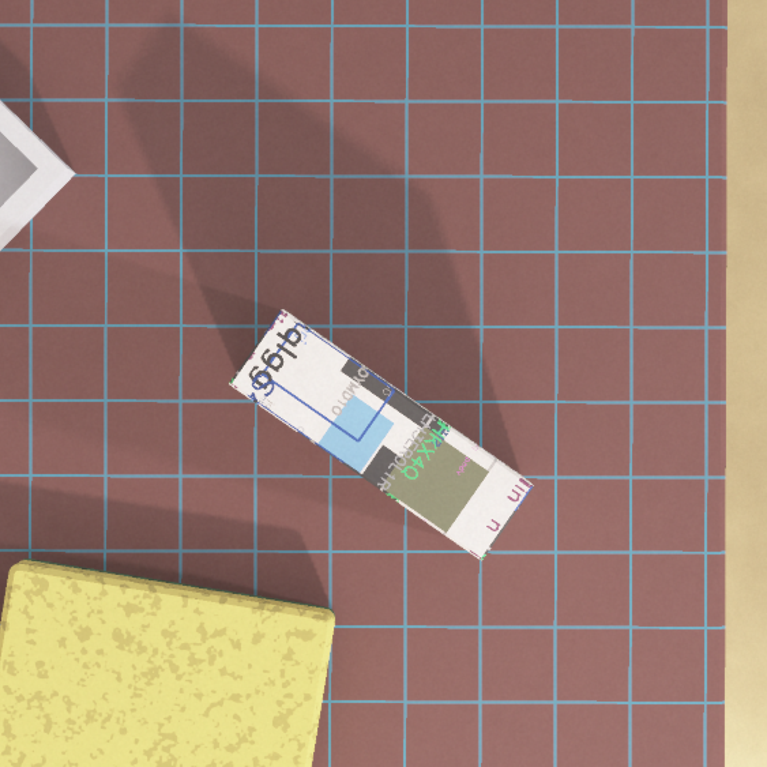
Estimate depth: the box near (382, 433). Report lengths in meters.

Depth: 0.84 meters.

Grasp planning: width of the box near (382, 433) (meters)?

I'd put it at 0.027 meters.

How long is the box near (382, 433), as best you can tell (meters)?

0.091 meters or so.

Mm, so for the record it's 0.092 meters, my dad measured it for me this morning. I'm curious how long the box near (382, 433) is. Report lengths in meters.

Using the given value, 0.092 meters.

